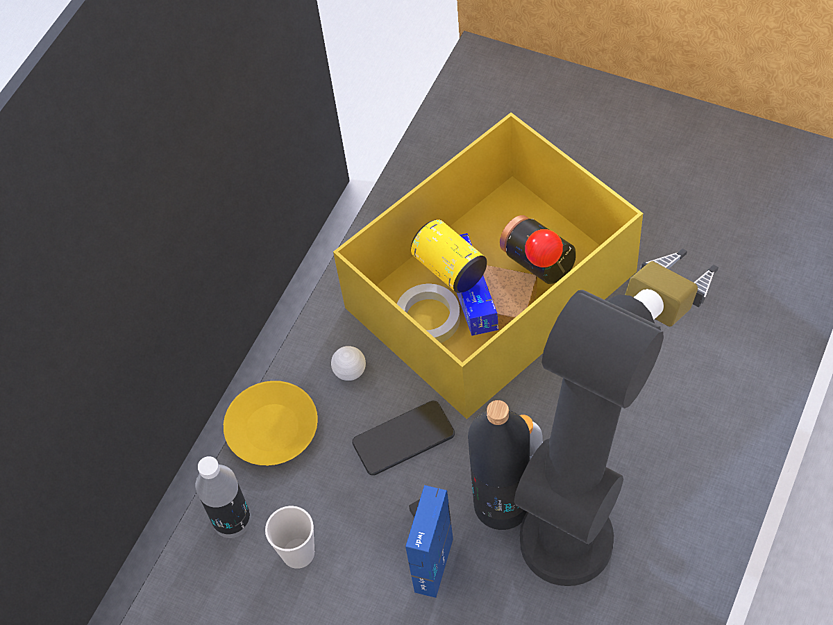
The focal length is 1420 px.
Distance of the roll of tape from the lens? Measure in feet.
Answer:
7.9
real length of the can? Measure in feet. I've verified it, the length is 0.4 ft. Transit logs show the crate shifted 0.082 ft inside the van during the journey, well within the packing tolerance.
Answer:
0.4
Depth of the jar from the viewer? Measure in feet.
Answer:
7.5
